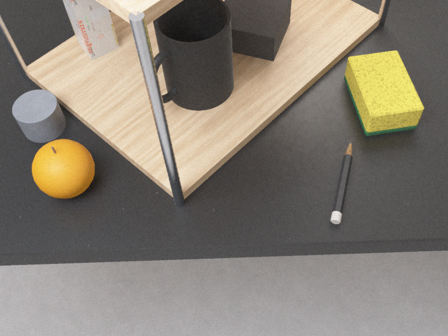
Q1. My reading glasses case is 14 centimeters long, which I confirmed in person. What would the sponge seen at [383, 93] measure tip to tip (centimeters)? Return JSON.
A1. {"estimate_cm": 10.5}

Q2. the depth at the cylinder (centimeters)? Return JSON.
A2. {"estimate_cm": 61.8}

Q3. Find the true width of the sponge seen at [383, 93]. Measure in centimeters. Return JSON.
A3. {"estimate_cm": 7.2}

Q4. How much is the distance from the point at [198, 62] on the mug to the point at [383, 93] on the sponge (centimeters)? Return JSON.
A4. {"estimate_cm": 22.1}

